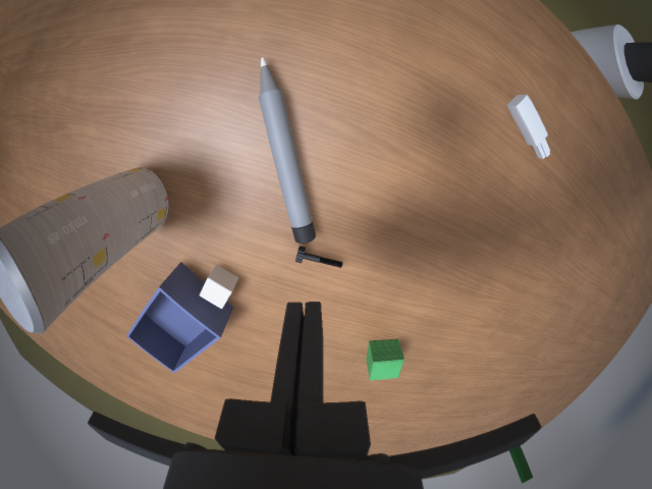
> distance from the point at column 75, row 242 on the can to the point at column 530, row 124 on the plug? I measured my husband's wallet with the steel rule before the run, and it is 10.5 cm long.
28.6 cm
